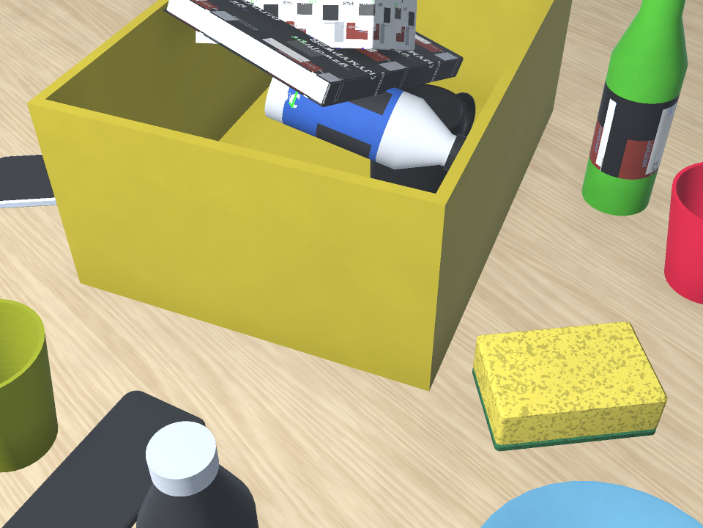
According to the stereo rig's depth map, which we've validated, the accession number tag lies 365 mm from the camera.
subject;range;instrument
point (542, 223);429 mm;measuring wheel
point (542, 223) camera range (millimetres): 429
